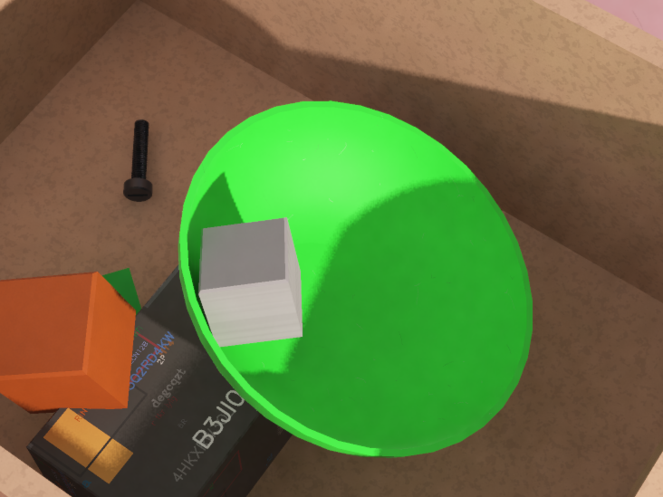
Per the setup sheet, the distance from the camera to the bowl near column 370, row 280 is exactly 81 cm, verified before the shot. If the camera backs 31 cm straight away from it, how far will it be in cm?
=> 112 cm
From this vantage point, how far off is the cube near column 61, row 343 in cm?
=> 73.1 cm
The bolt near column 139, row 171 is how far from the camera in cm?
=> 95.4 cm
